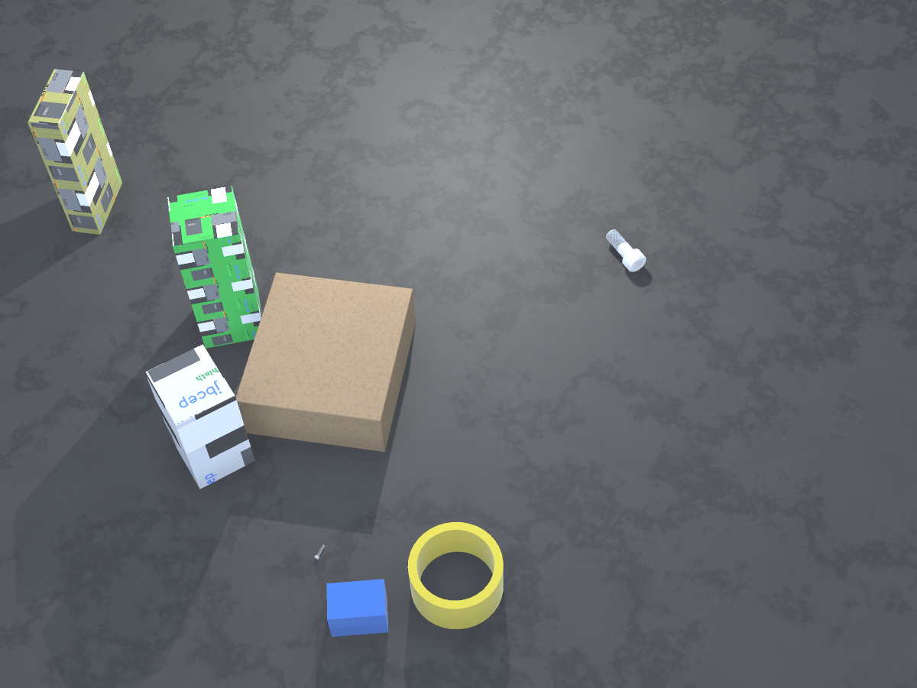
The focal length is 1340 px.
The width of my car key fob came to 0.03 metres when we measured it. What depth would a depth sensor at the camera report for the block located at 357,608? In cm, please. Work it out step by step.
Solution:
True size ≈ 5.7 cm
Edge pixels: (327, 610), (386, 605)
Apparent size = √((386 - 327)² + (610 - 605)²) = 59 px
Distance = focal length · true size / apparent size = 1340 · 5.7 / 59 = 129.5 cm
